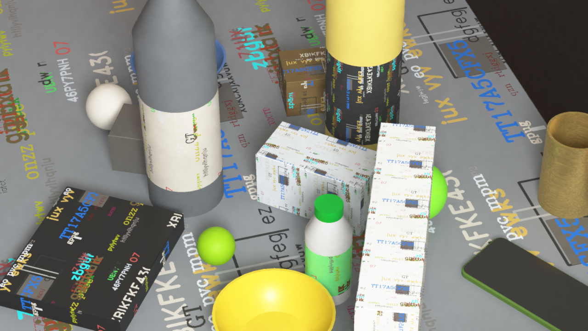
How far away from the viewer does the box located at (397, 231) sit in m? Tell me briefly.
I'd say 1.3 meters.
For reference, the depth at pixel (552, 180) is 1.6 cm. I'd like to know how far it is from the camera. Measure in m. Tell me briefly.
Roughly 1.6 meters. The 1.6 cm figure must have the wrong number or unit.
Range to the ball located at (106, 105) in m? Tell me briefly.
It's about 1.7 meters away.
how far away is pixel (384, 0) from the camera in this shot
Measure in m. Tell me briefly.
1.5 meters or so.
